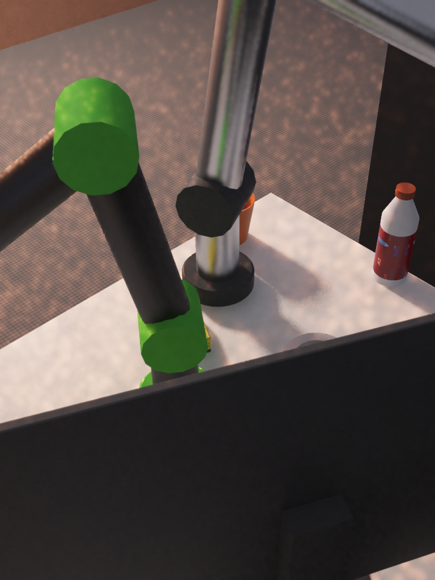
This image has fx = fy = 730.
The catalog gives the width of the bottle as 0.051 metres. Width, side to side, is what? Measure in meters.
0.051 m
